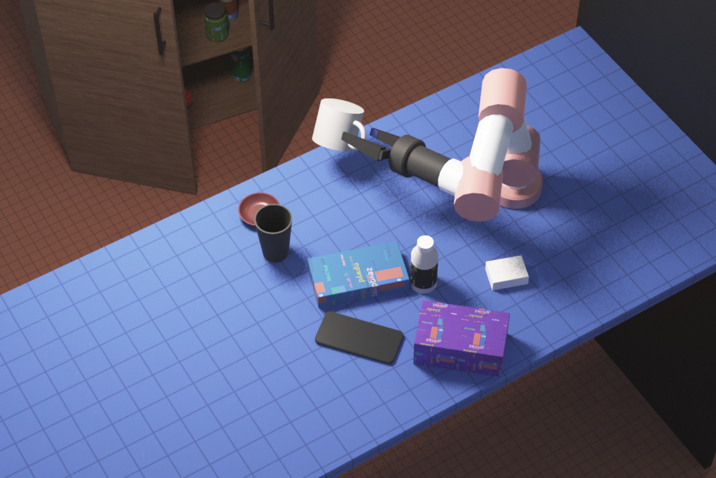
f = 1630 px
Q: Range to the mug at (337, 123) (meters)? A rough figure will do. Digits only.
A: 3.1
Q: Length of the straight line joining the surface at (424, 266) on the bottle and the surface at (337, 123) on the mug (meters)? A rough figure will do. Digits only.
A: 0.3
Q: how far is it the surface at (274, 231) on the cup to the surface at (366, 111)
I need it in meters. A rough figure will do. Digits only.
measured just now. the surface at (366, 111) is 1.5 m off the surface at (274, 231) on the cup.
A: 1.5
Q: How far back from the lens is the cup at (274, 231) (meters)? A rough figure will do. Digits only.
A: 3.1
